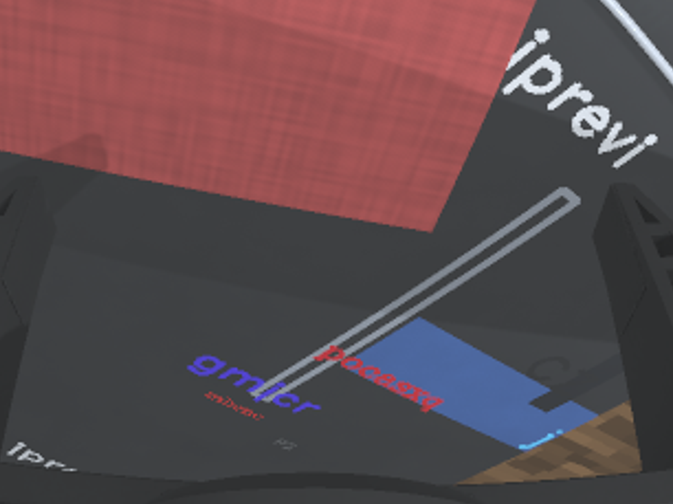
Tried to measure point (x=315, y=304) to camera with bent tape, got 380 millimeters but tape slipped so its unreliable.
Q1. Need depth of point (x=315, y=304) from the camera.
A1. 330 millimeters

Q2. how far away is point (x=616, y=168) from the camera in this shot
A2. 272 millimeters

